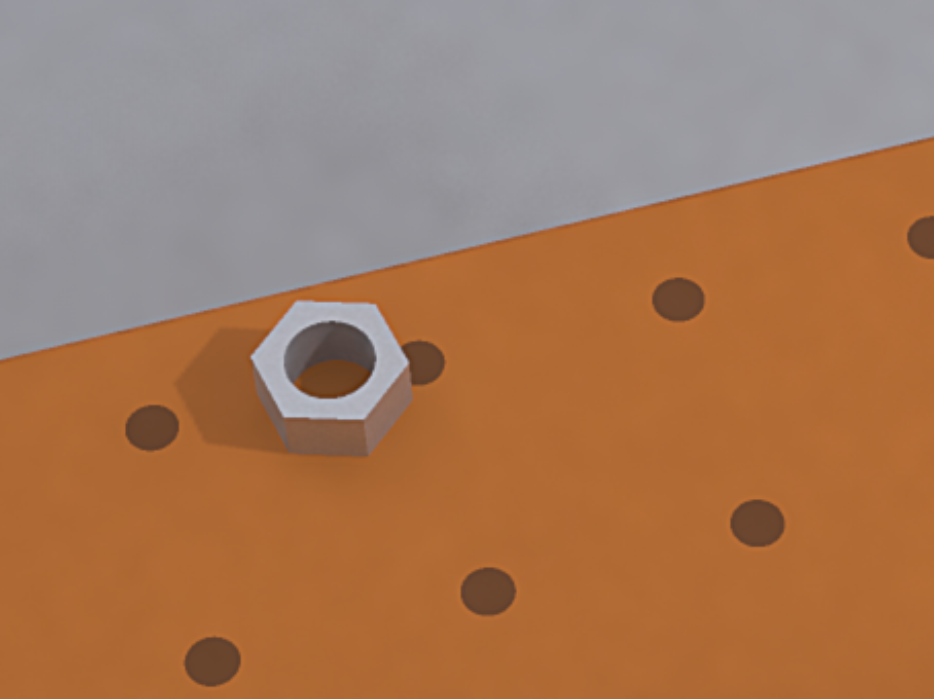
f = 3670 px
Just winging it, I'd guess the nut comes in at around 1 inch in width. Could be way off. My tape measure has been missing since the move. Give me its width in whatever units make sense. For the nut, the width is 0.9 inches.
